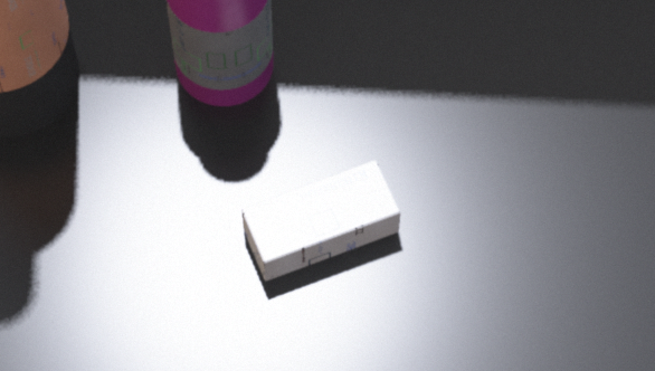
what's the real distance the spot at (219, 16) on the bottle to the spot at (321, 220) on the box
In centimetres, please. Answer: about 9.4 centimeters
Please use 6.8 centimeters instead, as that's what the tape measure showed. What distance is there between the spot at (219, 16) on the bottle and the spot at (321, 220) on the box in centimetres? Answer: 6.8 centimeters
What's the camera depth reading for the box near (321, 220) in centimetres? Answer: about 57.5 centimeters
